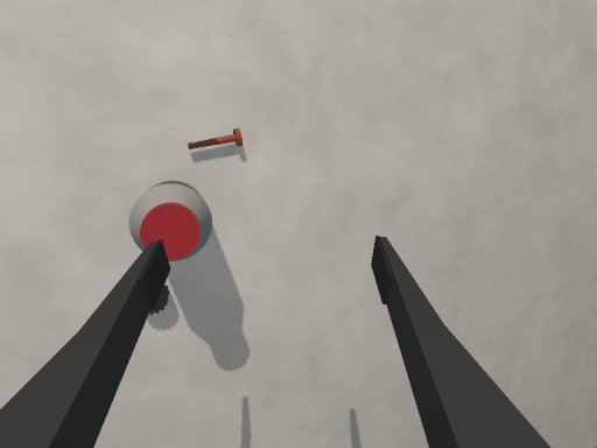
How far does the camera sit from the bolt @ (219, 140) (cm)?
26.9 centimetres

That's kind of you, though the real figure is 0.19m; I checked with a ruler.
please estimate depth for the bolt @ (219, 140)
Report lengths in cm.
19 centimetres

